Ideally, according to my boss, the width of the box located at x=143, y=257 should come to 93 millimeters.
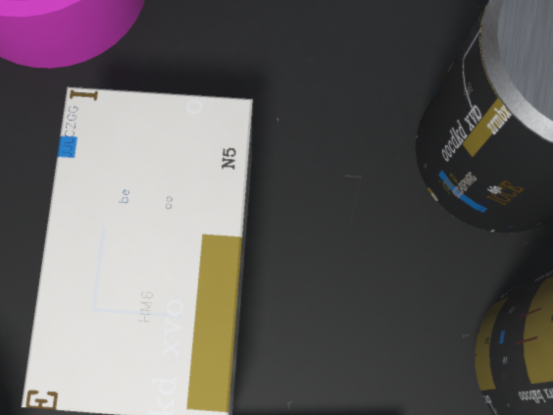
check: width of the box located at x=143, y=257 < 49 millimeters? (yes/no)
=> no
